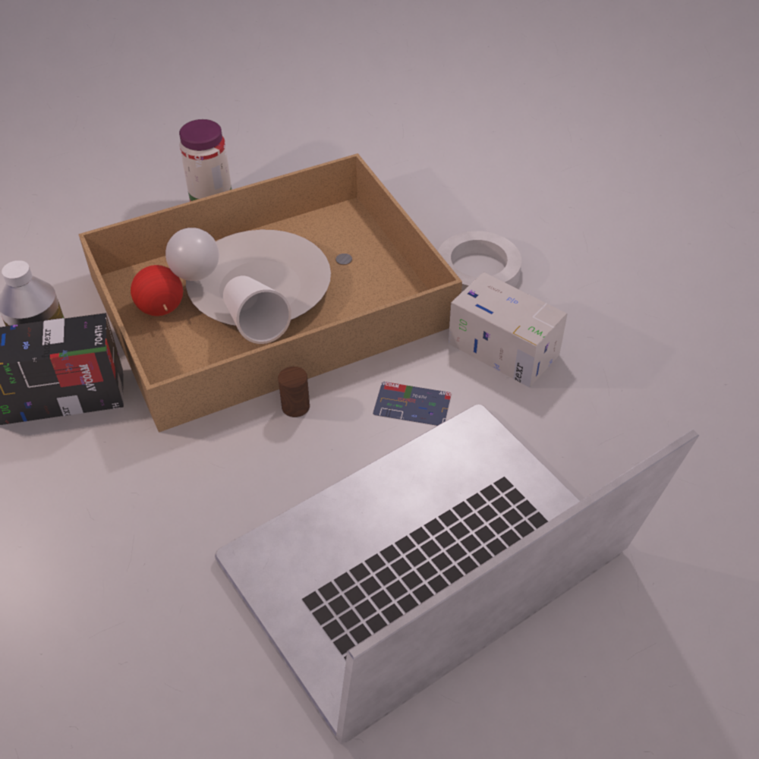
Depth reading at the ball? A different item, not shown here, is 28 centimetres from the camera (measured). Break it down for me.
True size ≈ 6.5 cm
Edges: (165, 254), (218, 254)
Size in pixels = 218 − 165 = 53 px
Focal length ≈ 970 px
Distance from the camera = focal length × true size / size in pixels = 970 × 6.5 / 53 = 119.0 cm
